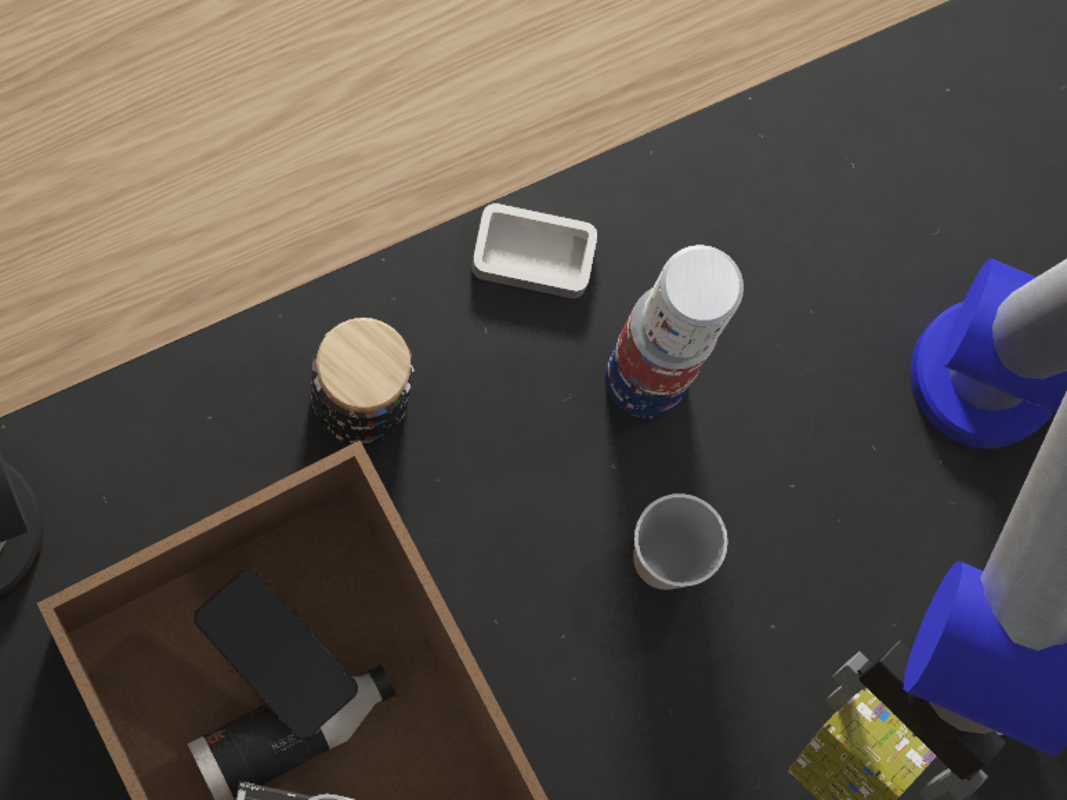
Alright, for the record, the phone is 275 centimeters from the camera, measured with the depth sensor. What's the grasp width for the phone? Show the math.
Distance ~ 275.0 cm (from the question)
Opposite edges: (245, 680), (306, 626)
Apparent size = sqrt((306 - 245)**2 + (680 - 626)**2) = 81 px
Focal length ~ 2790 px
True size = distance * apparent size / focal length = 275.0 * 81 / 2790 = 8.0 cm
